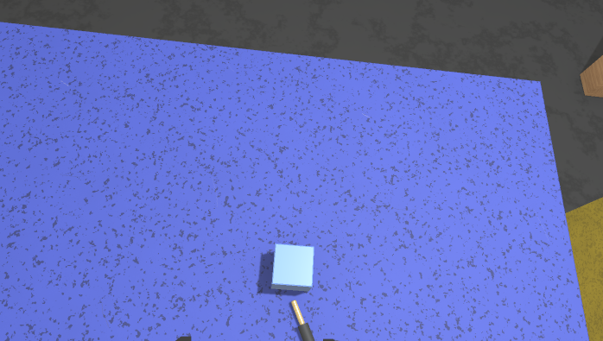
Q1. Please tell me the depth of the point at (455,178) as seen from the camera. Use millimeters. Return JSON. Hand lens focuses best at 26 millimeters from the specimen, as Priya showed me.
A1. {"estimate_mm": 362}

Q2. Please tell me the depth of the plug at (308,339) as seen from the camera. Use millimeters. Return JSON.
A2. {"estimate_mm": 294}

